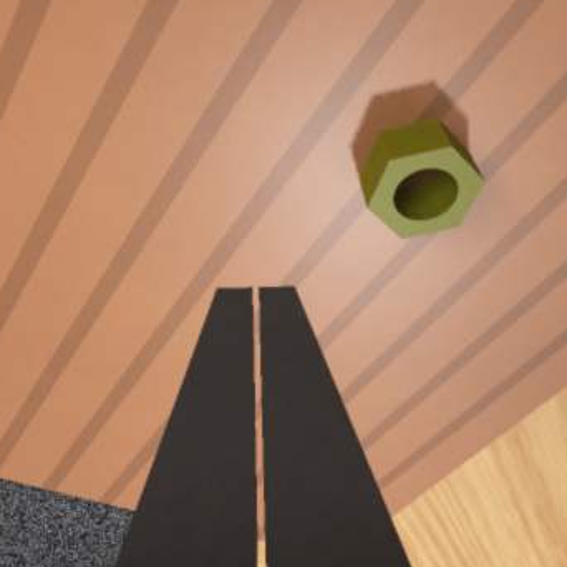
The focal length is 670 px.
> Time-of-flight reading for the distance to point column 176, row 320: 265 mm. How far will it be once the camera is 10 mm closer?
That comes to 255 mm.
